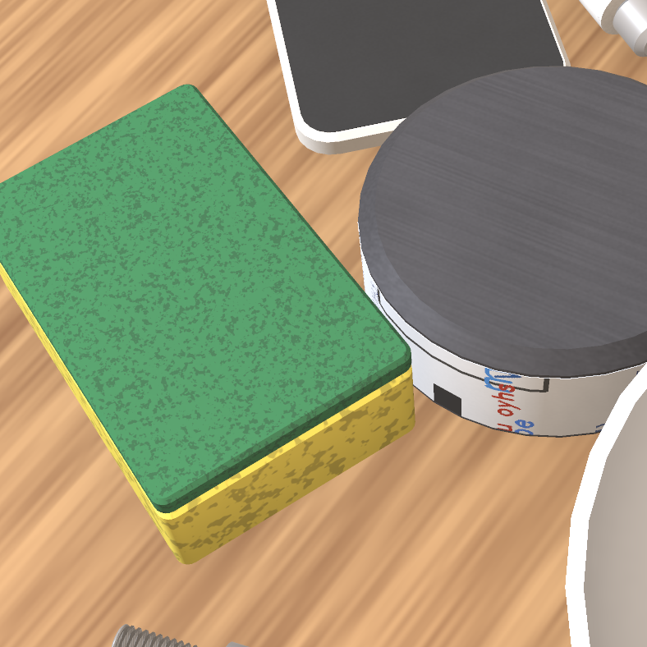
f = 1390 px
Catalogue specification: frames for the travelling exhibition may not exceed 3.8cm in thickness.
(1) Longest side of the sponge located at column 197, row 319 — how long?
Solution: Approximately 10cm.
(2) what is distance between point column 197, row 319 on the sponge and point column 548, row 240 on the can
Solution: 7.7cm or so.
